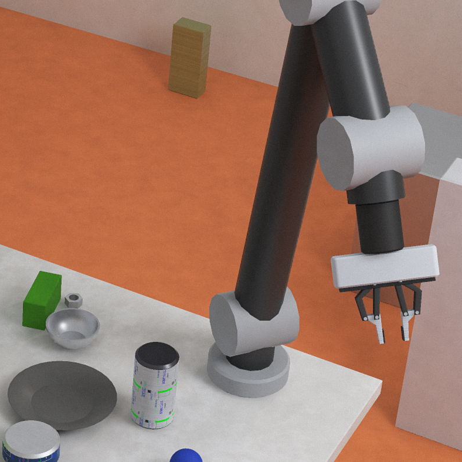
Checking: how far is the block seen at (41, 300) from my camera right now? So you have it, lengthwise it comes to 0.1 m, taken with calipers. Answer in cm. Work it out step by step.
Real span = 10.0 cm, as given
Opposite edges: (28, 326), (55, 273)
Span in the image = sqrt((55 - 28)^2 + (326 - 273)^2) = 59 px
Focal length ≈ 1810 px
Distance from the camera = focal length * real span / span in the image = 1810 * 10.0 / 59 = 306.8 cm
